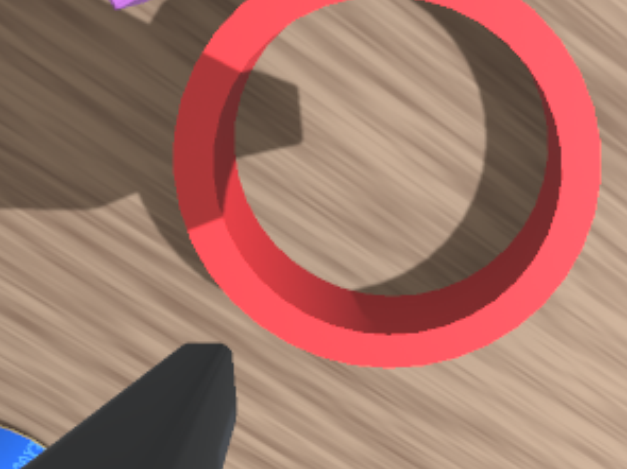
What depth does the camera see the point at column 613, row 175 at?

roughly 219 mm

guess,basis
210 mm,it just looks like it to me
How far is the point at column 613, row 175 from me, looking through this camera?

roughly 219 mm

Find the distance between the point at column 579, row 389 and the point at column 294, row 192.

roughly 92 mm

